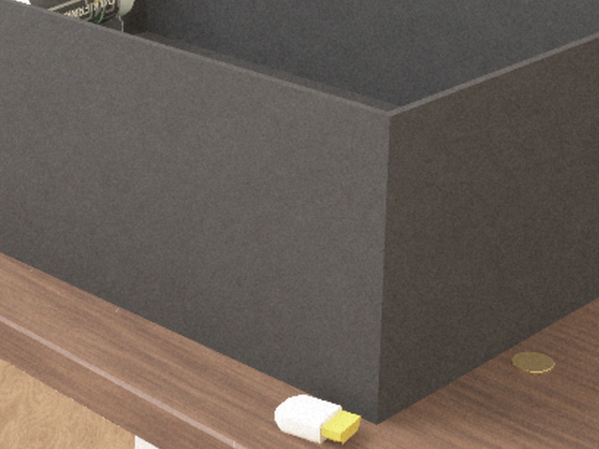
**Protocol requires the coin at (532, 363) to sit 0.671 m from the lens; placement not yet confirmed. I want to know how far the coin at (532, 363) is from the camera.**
About 0.914 m.

